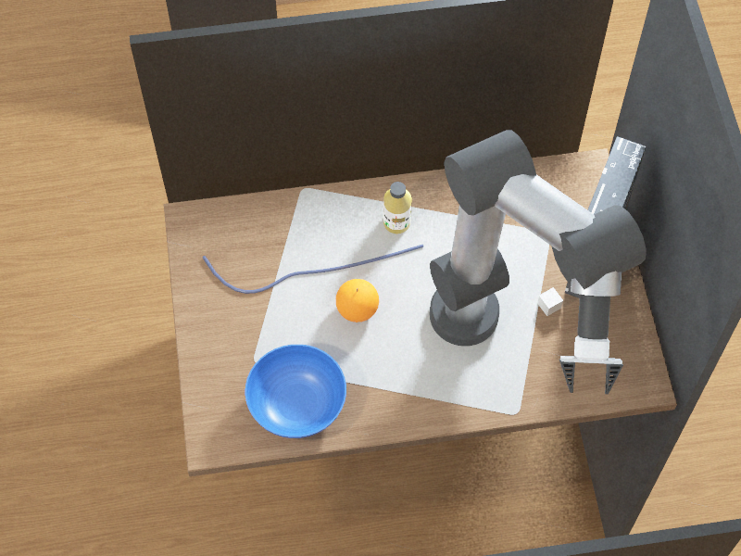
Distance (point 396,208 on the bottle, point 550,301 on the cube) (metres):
0.34
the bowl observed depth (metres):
2.61
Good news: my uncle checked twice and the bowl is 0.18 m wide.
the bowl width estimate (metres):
0.18
